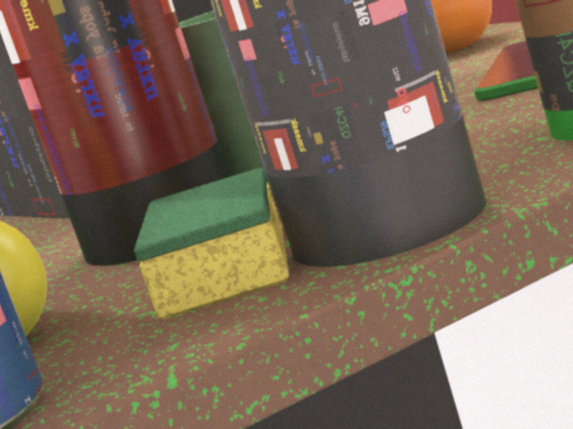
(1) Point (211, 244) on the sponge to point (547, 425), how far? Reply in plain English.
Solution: Just about 1333 millimeters.
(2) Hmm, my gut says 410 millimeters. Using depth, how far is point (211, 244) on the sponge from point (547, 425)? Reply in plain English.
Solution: Just about 1333 millimeters.
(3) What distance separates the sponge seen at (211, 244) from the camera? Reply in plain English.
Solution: That's 479 millimeters.
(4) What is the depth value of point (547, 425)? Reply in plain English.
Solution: It's 1712 millimeters away.
